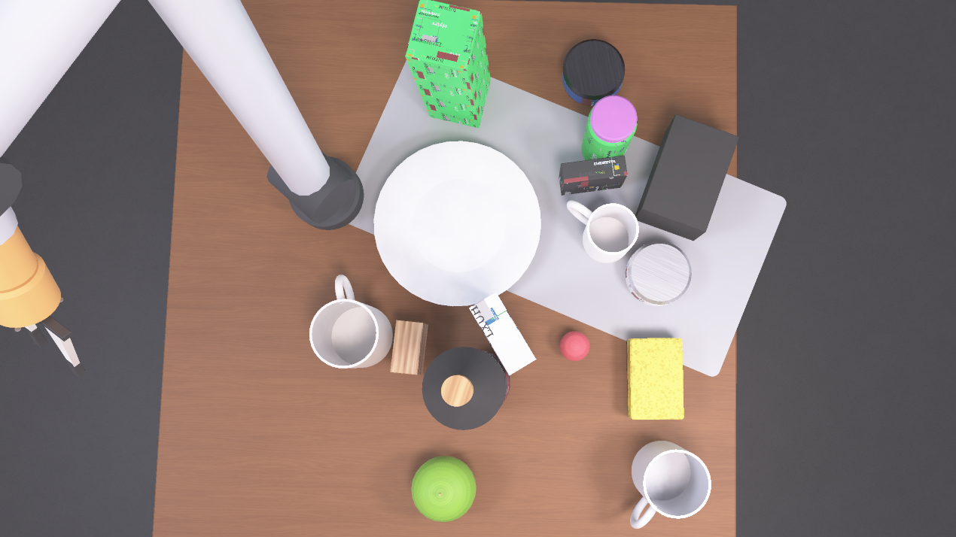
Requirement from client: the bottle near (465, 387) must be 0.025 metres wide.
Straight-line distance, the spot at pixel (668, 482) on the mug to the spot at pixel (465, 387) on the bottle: 0.417 metres.
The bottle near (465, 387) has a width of 0.085 metres.
